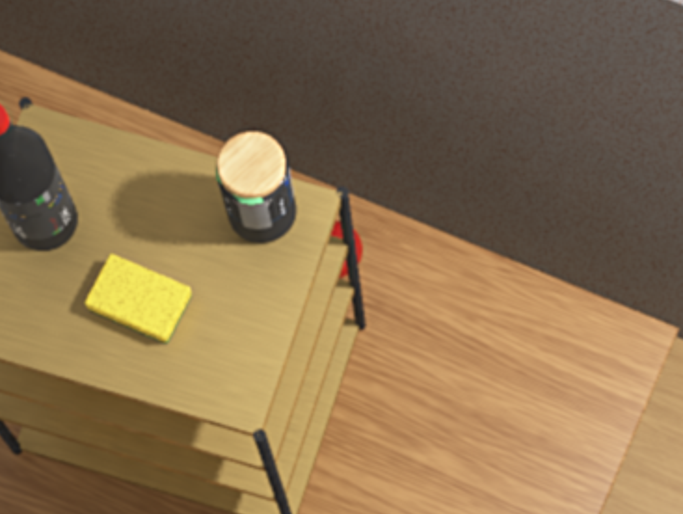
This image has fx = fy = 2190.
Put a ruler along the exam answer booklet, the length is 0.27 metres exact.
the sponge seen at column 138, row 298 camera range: 2.43 metres
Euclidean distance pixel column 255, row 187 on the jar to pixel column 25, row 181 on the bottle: 0.24 metres
